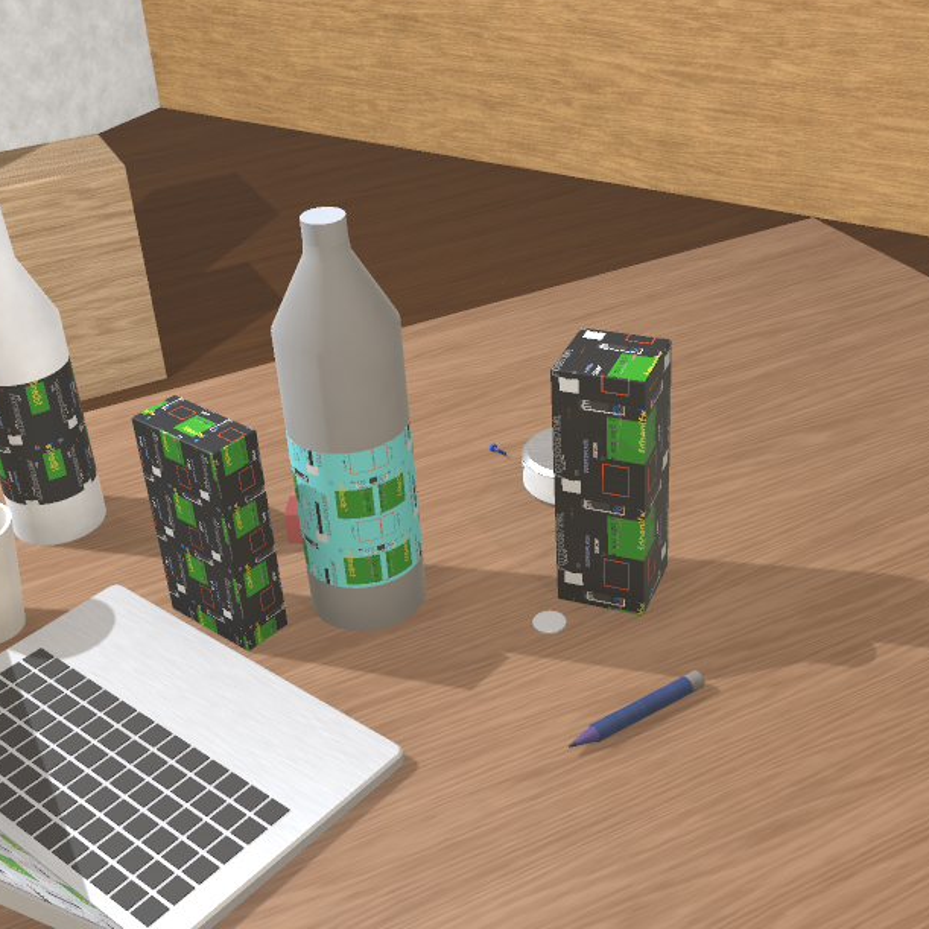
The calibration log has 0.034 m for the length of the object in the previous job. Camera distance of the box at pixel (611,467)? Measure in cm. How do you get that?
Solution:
Actual size ~ 8.5 cm
Edges: (553, 470), (667, 473)
Size in pixels = sqrt((667 - 553)**2 + (473 - 470)**2) = 114 px
Focal length ~ 1390 px
Distance from the camera = focal length * actual size / size in pixels = 1390 * 8.5 / 114 = 103.6 cm
